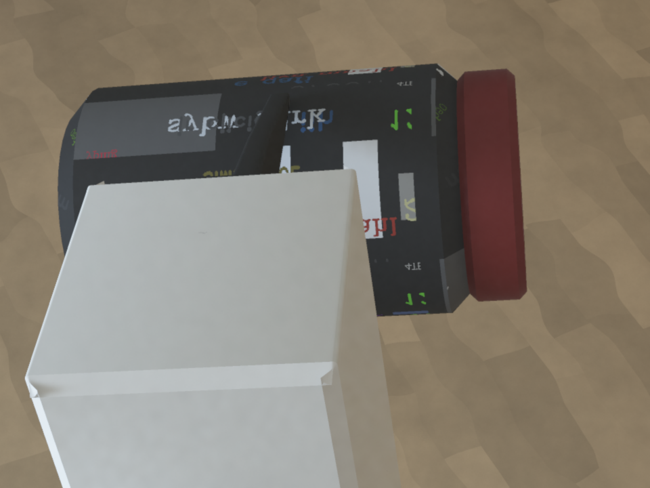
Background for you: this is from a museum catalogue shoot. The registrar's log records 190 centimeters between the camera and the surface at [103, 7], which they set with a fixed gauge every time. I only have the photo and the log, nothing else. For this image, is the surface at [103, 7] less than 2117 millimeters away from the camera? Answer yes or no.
Yes
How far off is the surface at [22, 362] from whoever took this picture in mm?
1562 millimeters
